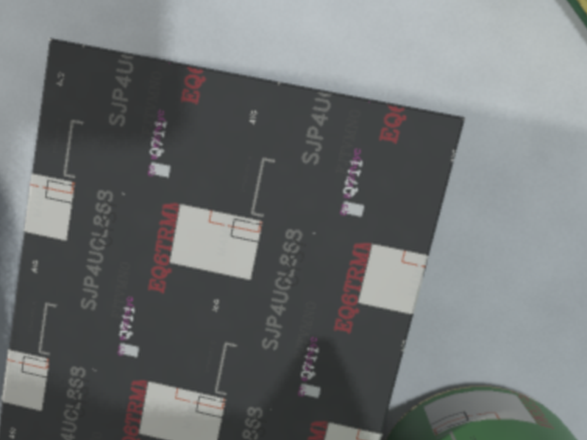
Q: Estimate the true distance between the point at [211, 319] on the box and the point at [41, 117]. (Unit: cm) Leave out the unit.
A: 7
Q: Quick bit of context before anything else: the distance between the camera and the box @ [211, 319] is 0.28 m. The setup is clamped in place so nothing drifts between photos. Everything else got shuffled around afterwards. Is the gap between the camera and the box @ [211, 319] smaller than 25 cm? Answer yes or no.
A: no
